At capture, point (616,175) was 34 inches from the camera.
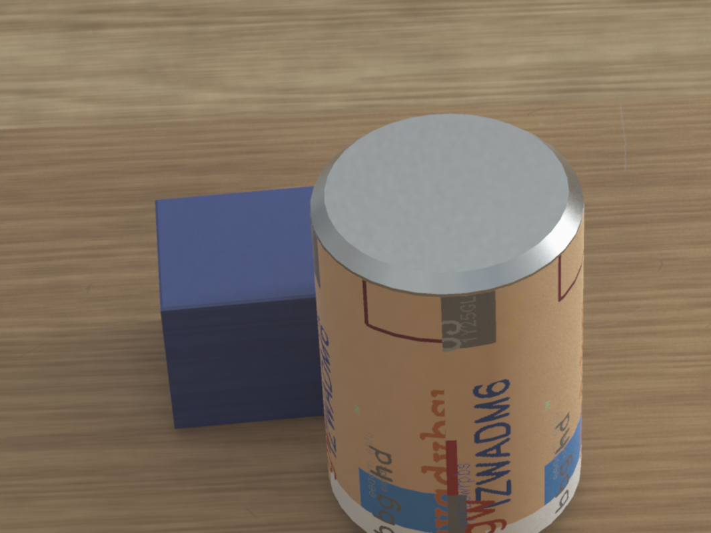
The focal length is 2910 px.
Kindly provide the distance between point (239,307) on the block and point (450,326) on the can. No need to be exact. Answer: 3 inches
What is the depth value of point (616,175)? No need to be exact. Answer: 34 inches
